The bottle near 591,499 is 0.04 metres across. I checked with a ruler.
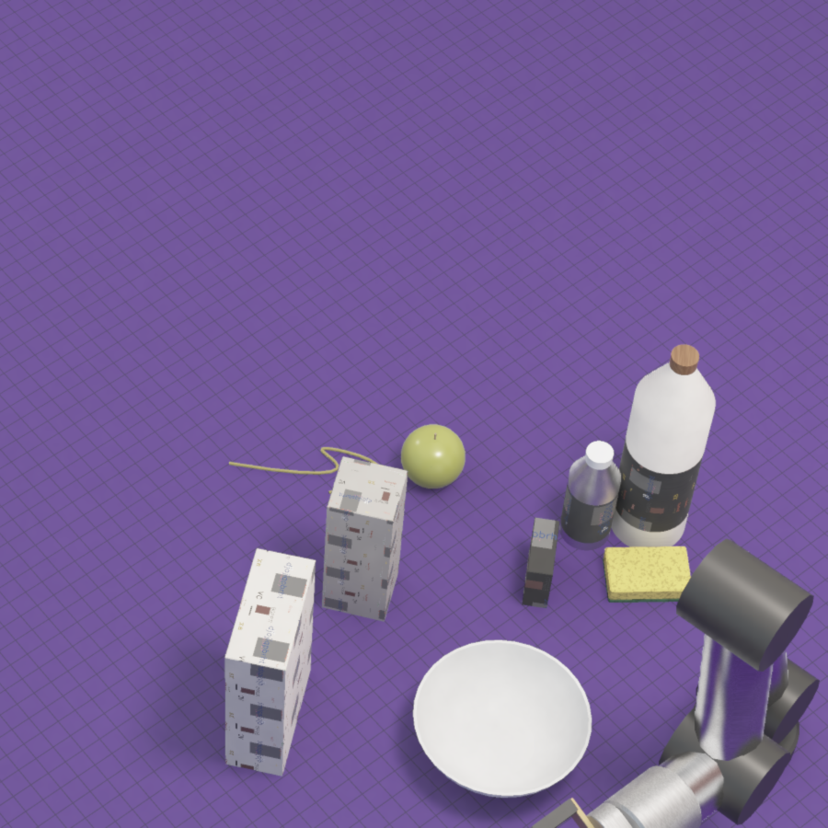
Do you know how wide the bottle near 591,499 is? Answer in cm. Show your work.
Real size = 4.0 cm (as stated)
There's nothing to calculate: the width is 4.0 cm.
